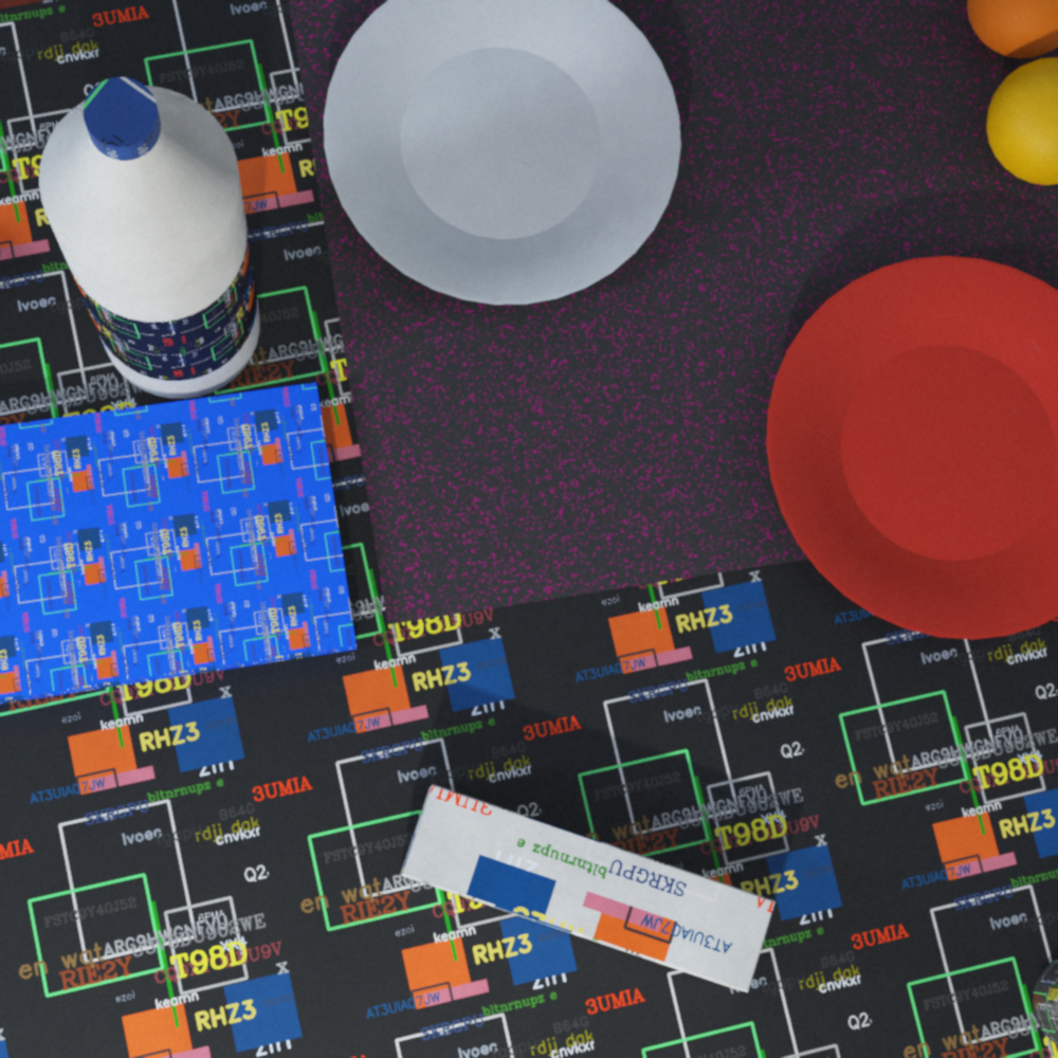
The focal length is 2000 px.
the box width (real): 0.049 m
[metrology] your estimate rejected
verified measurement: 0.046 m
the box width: 0.046 m
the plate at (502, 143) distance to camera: 1.09 m
